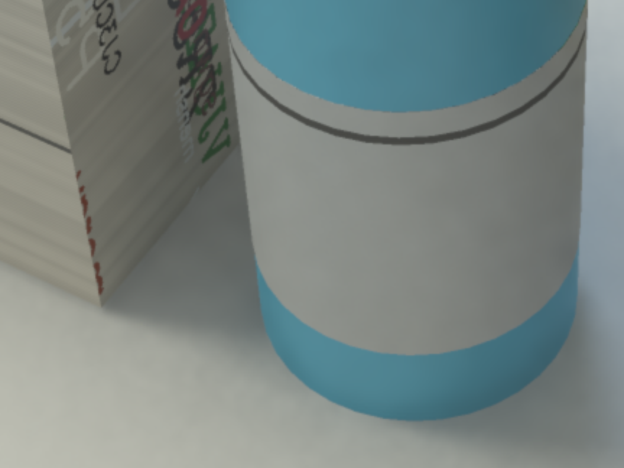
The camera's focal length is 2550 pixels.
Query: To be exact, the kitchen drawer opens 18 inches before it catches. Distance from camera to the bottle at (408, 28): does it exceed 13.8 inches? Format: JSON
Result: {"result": false}
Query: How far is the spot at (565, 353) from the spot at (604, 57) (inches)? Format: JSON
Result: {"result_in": 2.2}
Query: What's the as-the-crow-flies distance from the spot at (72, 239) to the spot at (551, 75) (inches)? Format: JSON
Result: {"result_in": 3.1}
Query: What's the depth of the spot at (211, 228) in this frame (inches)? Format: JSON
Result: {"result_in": 14.6}
